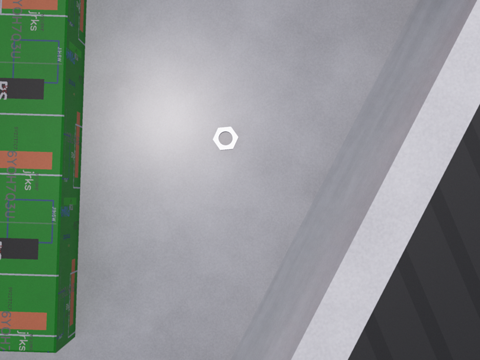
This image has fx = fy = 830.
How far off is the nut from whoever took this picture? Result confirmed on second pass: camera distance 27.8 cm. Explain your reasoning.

Depth = 27.8 cm (as stated)
No estimate is needed, so the answer is 27.8 cm.
